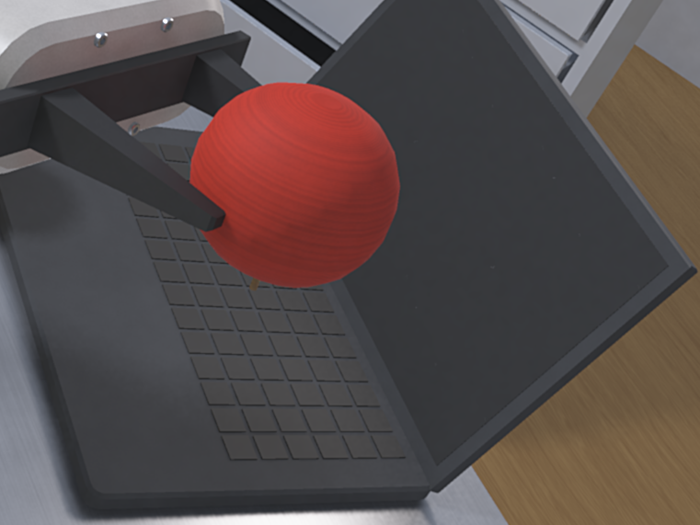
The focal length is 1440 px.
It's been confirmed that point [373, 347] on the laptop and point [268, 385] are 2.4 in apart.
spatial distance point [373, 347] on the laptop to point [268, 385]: 2.4 in
